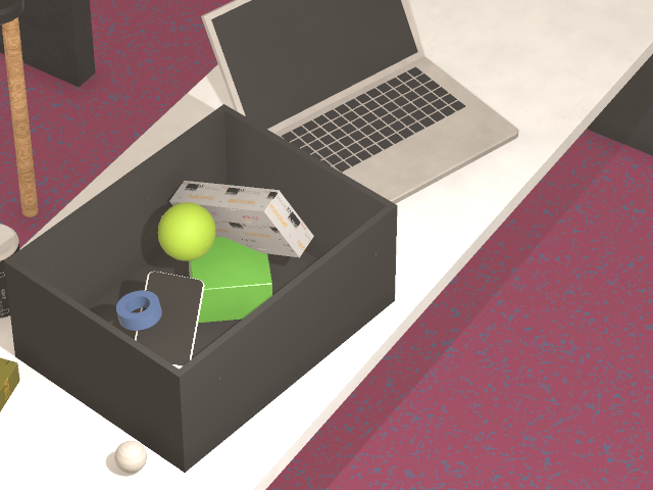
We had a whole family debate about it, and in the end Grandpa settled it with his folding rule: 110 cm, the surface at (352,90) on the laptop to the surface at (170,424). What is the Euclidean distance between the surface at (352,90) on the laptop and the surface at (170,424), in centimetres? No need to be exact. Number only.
110
